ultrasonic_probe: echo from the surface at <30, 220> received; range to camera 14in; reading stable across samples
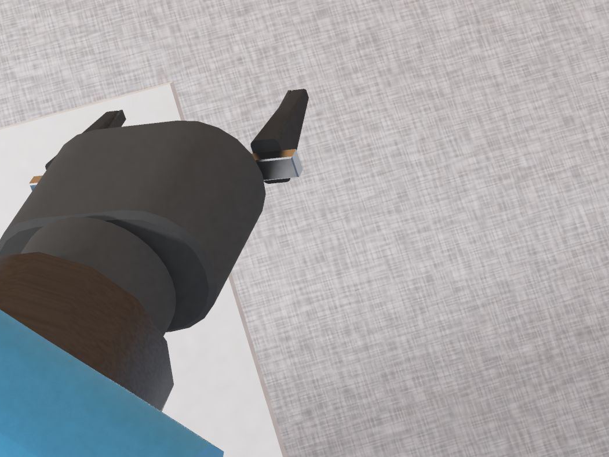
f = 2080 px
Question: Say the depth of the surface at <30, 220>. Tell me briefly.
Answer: According to the information above, 14in.

